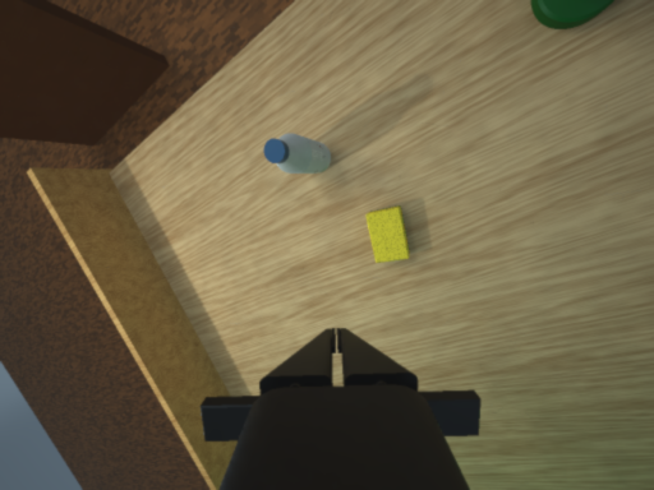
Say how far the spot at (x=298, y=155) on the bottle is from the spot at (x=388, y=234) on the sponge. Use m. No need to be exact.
0.19 metres.
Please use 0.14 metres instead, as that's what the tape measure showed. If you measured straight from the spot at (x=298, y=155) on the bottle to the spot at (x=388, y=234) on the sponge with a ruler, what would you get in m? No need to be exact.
0.14 metres.
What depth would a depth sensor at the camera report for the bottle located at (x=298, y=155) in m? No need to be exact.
0.26 metres.
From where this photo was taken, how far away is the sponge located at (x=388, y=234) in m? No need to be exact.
0.31 metres.
